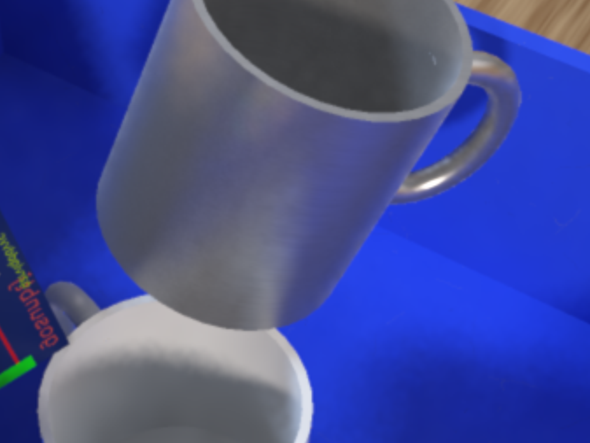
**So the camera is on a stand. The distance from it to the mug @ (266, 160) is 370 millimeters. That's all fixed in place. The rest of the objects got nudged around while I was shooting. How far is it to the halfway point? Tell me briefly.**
Going by the figure you gave, it's 185 millimeters.

